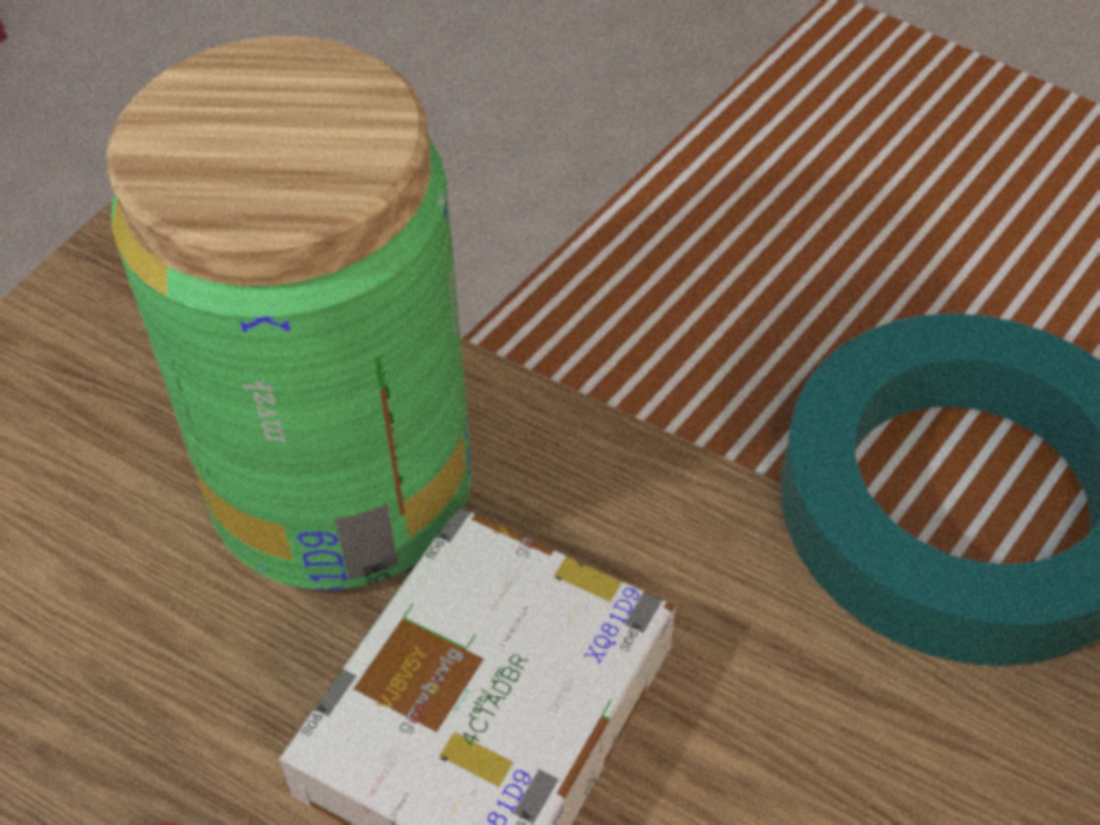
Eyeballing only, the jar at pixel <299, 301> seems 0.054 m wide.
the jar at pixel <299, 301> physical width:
0.079 m
